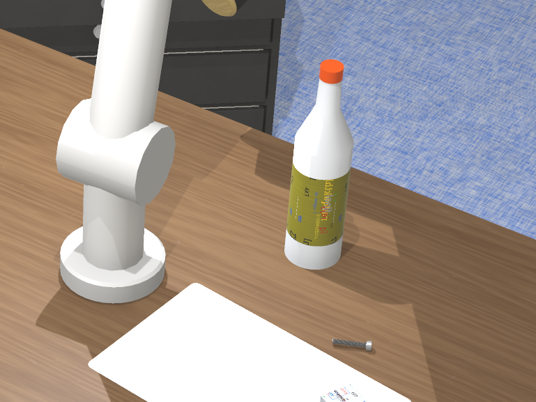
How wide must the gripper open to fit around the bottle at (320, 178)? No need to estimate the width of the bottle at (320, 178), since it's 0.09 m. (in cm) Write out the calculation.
True span ≈ 9.0 cm, as given
So the width is 9.0 cm.
